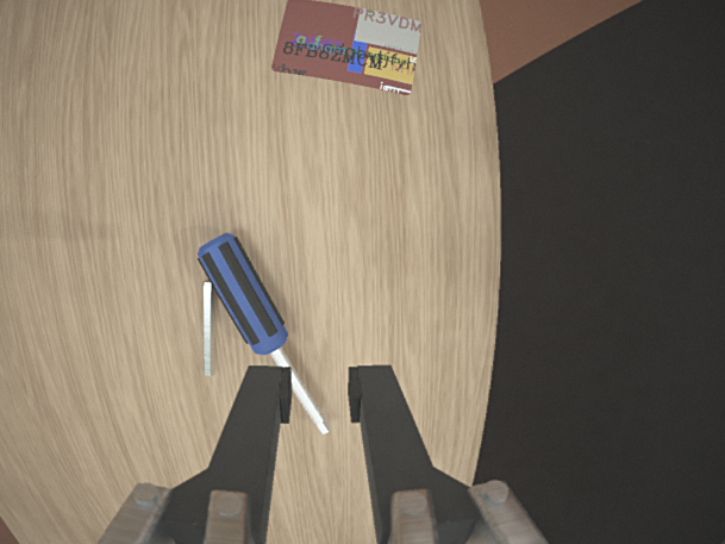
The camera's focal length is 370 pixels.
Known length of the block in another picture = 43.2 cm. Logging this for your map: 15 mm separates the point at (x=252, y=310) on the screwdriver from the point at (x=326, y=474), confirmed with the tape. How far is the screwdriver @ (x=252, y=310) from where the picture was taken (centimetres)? Around 20.1 cm.
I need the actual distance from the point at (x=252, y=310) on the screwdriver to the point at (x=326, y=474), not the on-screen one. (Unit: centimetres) That 15 mm doesn't fit this picture. I'd estimate 15.4 cm.
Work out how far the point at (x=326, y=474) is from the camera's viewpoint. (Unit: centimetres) Looks like 25.9 cm.
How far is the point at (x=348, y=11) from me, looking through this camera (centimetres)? Somewhere near 19.1 cm.
